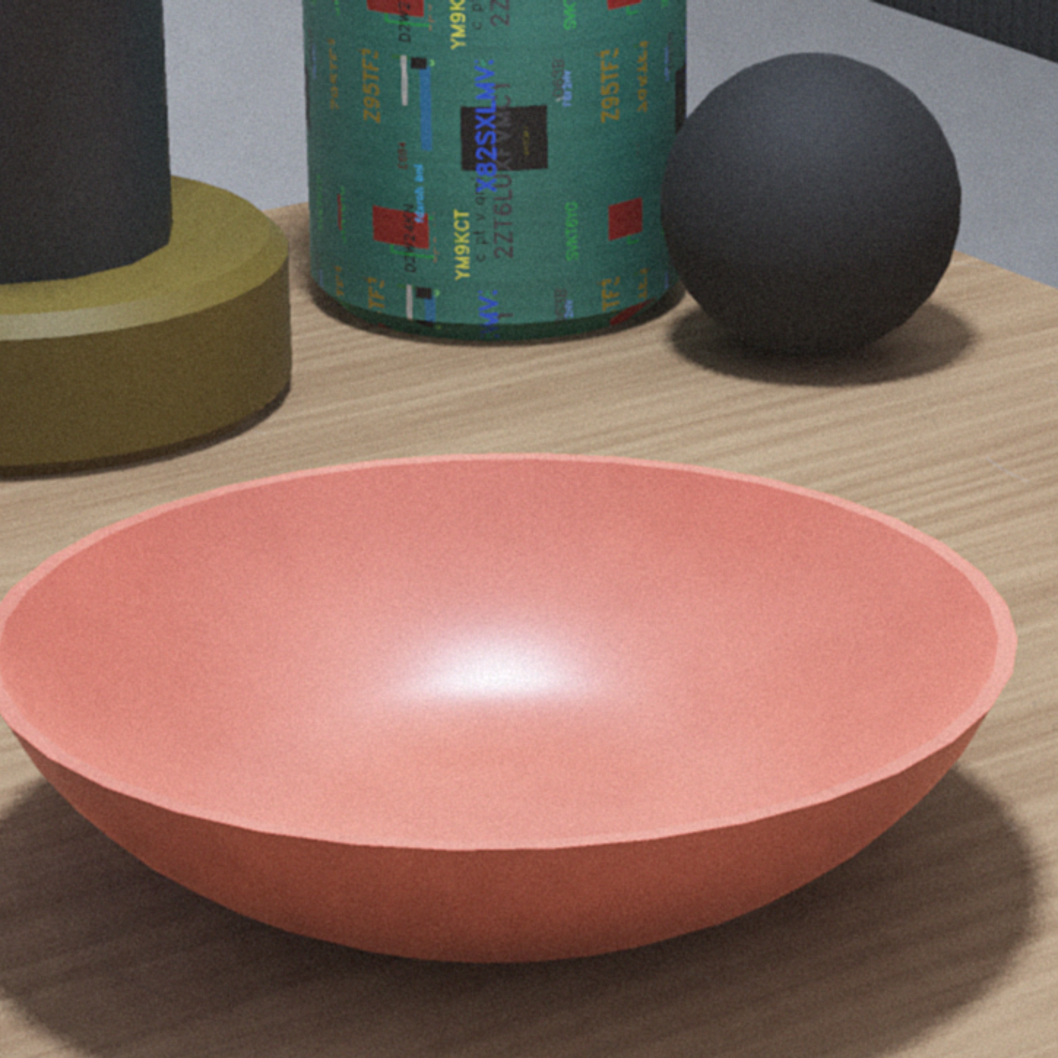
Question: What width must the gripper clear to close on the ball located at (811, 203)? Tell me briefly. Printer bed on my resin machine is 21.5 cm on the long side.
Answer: Just about 6.5 cm.

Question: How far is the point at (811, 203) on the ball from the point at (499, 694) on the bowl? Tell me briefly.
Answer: Roughly 19.7 cm.

